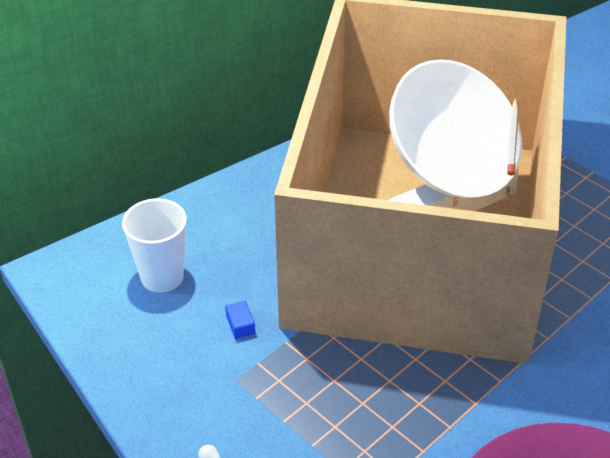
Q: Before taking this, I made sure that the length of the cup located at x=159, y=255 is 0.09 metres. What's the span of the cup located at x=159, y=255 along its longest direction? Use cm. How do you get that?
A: True size = 9.0 cm, as given
Answer: 9.0 cm
